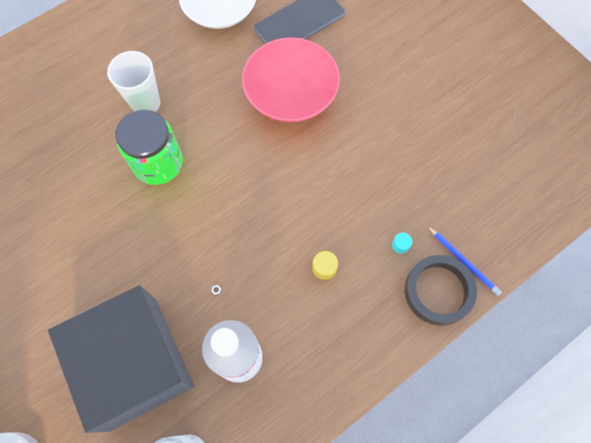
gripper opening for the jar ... 3 in.
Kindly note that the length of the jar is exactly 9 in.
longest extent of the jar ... 9 in.
